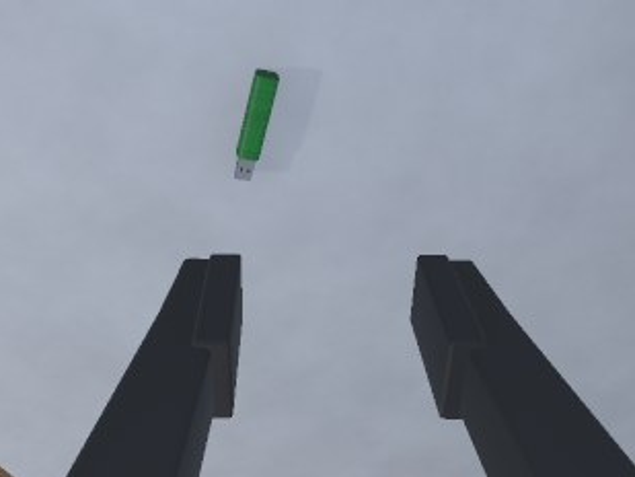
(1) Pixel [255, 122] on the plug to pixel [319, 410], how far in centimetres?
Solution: Approximately 22 cm.
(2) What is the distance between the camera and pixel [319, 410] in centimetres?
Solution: The depth is 41.6 cm.
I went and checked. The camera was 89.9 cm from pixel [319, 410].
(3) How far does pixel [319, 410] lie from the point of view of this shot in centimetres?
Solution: 89.9 cm from the camera.
